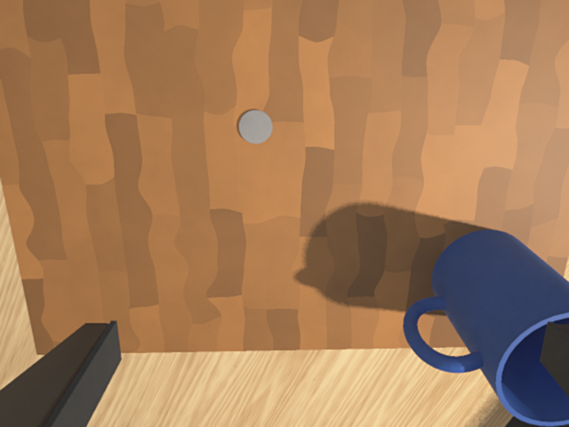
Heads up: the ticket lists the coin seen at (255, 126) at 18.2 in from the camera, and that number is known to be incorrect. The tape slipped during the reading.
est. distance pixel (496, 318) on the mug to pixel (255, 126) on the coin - 7.6 in
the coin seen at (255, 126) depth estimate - 13.1 in
